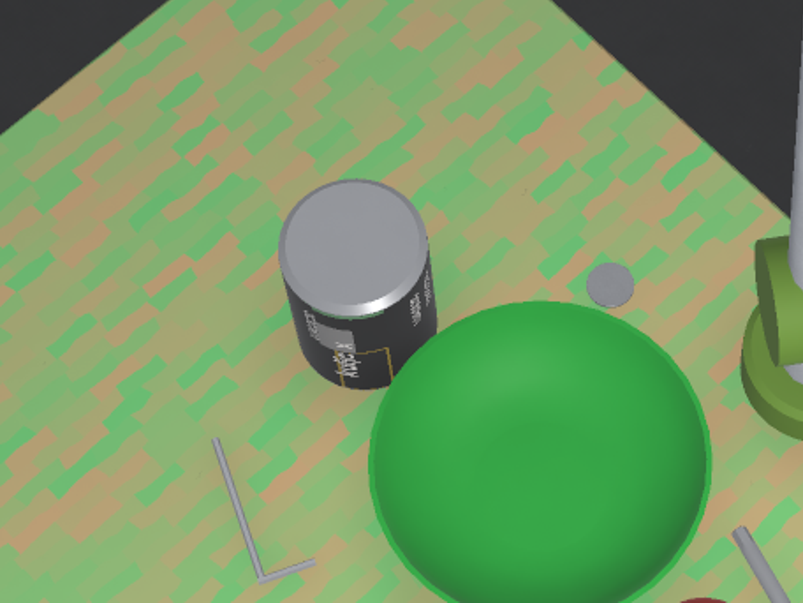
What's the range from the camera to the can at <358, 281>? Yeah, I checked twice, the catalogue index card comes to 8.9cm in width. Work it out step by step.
Real span ≈ 7.3 cm
Edge pixels: (288, 301), (430, 267)
Span in pixels = √((430 - 288)² + (301 - 267)²) = 146 px
Focal length ≈ 2790 px
Depth = focal length × real span / span in pixels = 2790 × 7.3 / 146 = 139.5 cm
